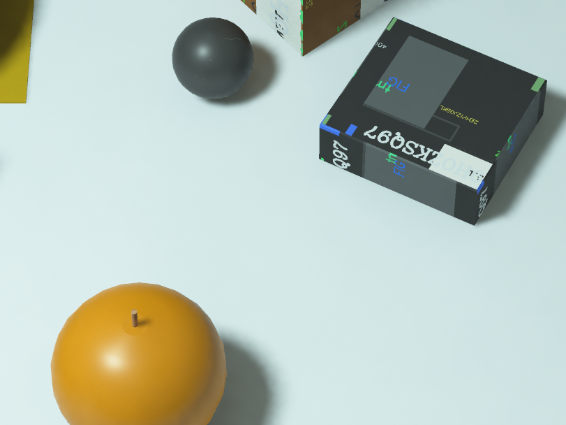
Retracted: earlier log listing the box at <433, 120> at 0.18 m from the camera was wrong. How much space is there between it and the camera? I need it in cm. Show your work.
Actual size ≈ 8.8 cm
Endpoints: (348, 83), (517, 155)
Size in pixels = √((517 - 348)² + (155 - 83)²) = 184 px
Focal length ≈ 2660 px
Depth = focal length × actual size / size in pixels = 2660 × 8.8 / 184 = 127.2 cm
